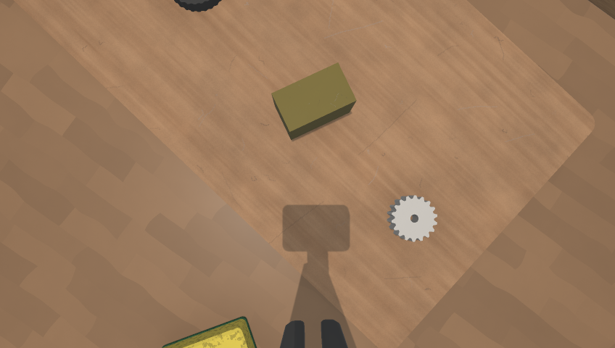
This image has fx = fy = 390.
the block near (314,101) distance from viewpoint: 286 mm
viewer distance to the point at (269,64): 329 mm
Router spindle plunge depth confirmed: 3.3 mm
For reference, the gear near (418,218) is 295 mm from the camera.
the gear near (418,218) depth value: 295 mm
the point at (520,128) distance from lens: 317 mm
